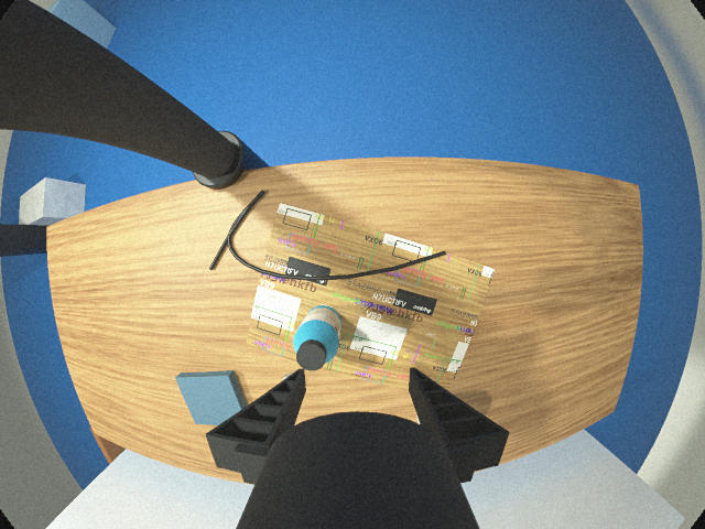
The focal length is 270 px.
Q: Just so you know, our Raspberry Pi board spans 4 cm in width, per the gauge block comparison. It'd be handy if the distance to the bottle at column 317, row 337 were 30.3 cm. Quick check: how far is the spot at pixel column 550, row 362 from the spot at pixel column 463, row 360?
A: About 20 cm
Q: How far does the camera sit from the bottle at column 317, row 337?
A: About 27 cm
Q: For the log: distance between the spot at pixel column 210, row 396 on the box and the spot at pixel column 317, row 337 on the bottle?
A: About 26.3 cm
